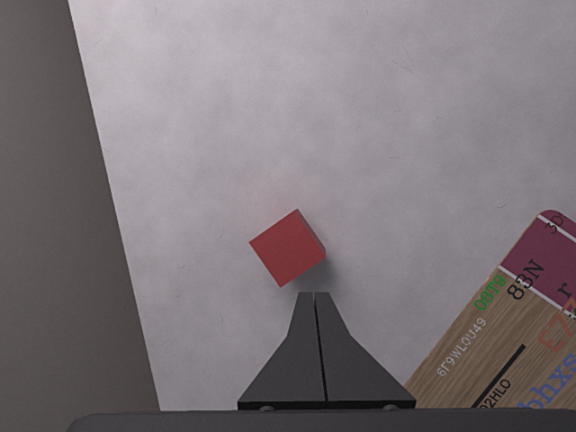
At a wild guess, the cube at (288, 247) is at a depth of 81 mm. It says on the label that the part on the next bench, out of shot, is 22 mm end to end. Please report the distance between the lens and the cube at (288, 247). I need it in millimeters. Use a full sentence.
The z-distance from the camera to the cube at (288, 247) is 241 mm.
